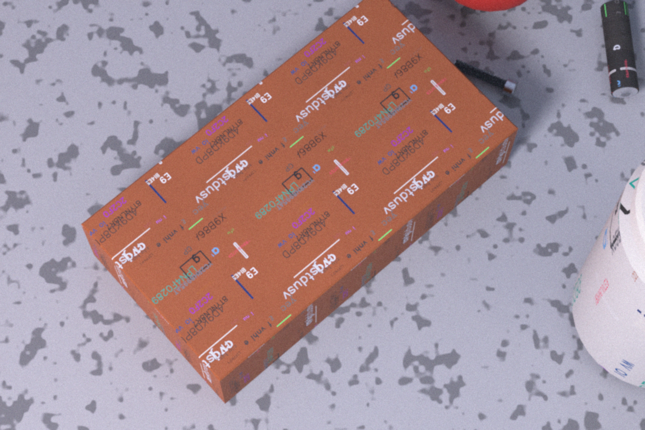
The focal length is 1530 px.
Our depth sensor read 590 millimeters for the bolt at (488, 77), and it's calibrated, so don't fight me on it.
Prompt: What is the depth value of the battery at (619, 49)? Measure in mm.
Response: 588

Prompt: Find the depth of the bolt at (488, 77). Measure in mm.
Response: 590

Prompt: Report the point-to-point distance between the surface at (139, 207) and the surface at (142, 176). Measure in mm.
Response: 12

